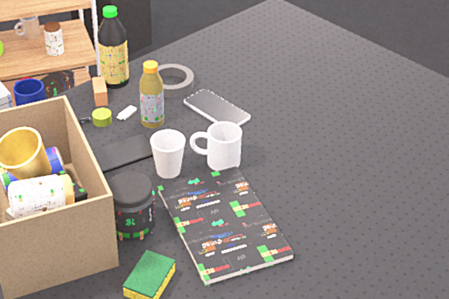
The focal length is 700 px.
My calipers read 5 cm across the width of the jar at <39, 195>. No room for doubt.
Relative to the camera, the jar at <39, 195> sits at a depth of 101 cm.
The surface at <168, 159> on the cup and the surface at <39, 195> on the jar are 29 cm apart.
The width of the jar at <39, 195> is 5 cm.
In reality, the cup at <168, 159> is 5 cm wide.
